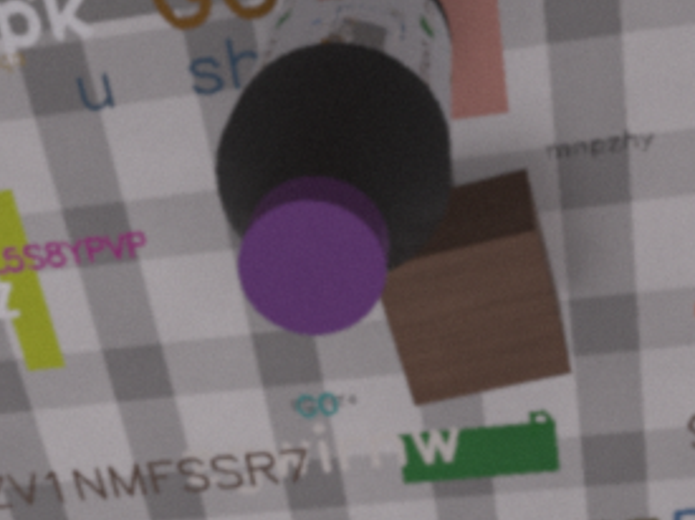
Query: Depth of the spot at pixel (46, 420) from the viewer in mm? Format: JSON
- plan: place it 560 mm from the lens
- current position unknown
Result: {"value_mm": 467}
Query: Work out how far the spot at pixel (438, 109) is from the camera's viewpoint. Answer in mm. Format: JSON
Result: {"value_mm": 294}
